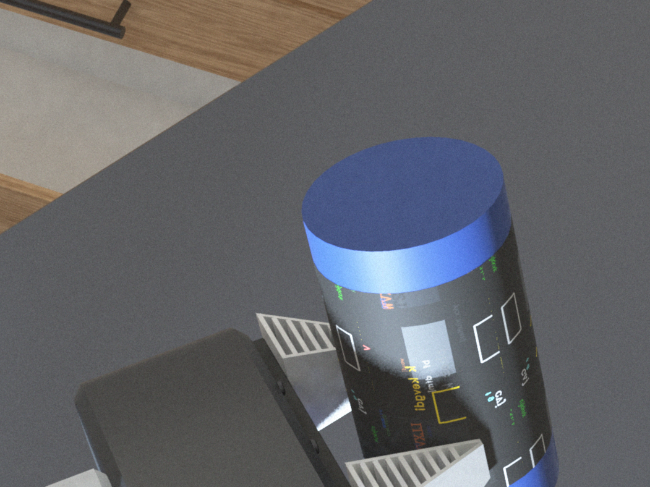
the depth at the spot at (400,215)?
645 mm
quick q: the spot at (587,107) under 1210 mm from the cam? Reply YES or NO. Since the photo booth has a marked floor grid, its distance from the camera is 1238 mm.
NO
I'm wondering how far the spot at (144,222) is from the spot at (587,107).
258 mm
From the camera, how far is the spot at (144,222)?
1204 mm
